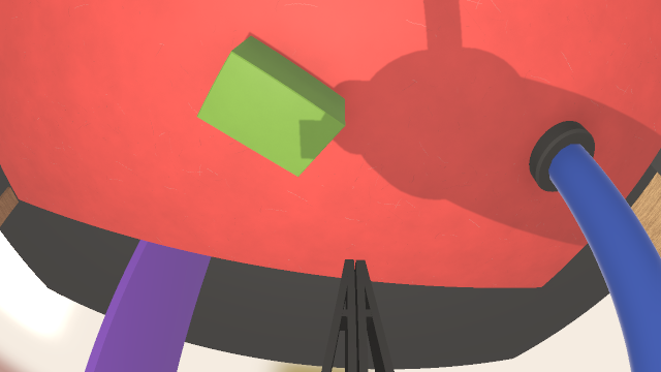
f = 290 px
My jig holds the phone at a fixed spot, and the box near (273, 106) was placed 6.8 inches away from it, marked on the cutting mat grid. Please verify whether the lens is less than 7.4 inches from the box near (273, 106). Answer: Yep.
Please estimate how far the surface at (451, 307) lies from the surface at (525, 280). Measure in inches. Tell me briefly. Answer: Straight line: 79.1 inches.
